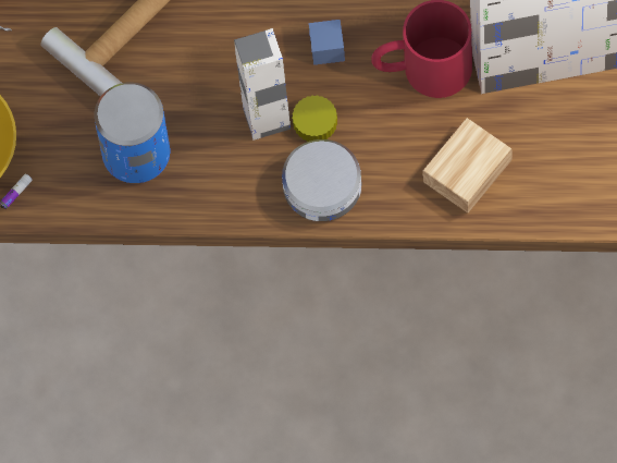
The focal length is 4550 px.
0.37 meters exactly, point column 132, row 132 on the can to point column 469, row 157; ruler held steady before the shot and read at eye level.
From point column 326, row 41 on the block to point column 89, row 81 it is 0.26 meters.
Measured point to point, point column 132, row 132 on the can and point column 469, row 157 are 0.37 meters apart.
